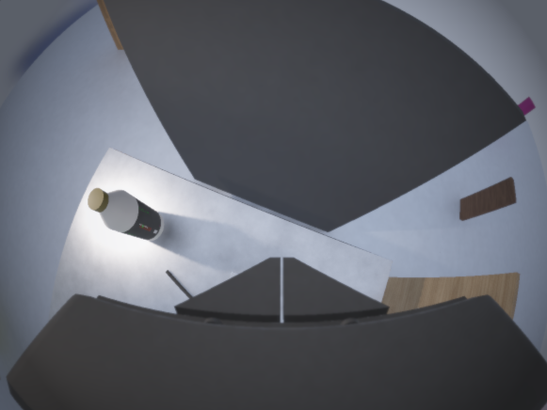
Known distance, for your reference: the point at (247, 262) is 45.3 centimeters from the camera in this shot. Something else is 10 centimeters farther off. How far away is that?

55.3 centimeters.

